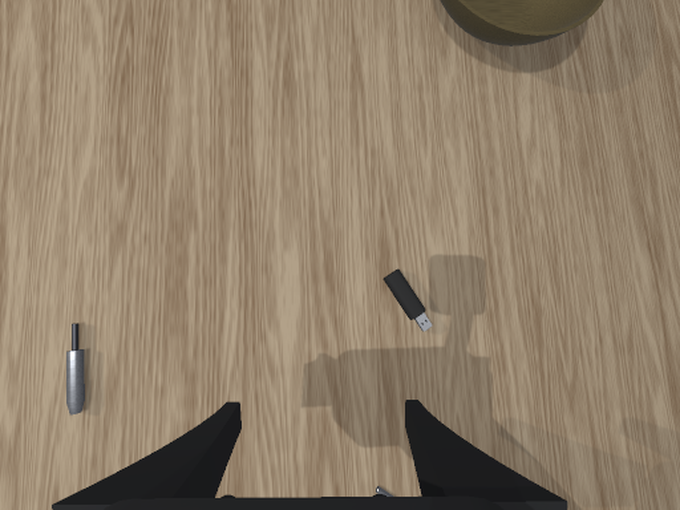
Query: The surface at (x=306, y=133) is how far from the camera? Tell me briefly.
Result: 261 mm, roughly.
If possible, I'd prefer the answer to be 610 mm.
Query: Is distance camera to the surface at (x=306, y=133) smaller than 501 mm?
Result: yes
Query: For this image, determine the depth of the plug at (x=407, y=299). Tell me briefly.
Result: About 240 mm from the camera.
